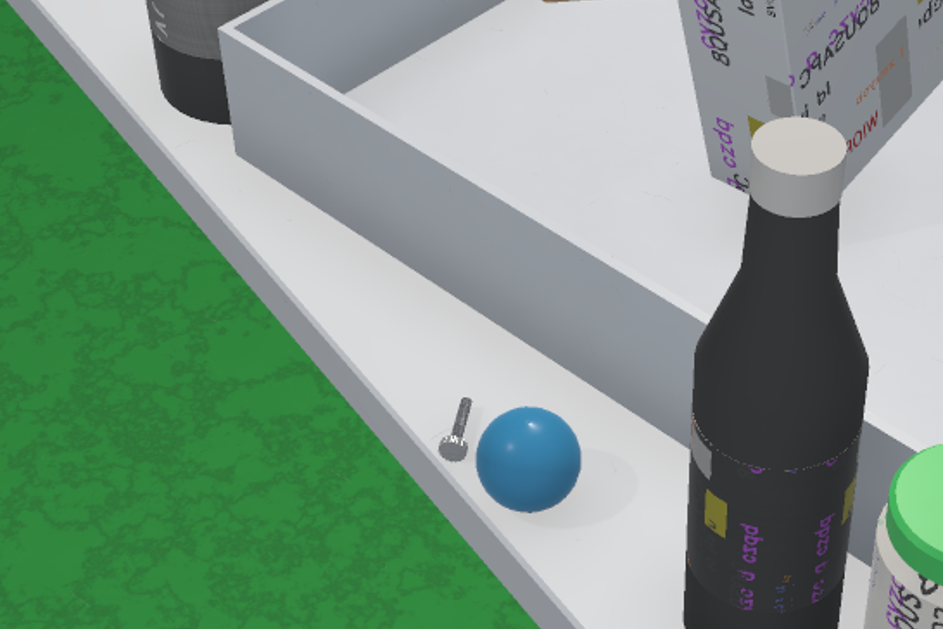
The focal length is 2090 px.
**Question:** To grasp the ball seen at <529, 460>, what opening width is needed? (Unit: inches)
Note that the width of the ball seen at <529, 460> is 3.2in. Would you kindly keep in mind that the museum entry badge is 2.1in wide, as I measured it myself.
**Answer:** 3.2in wide.

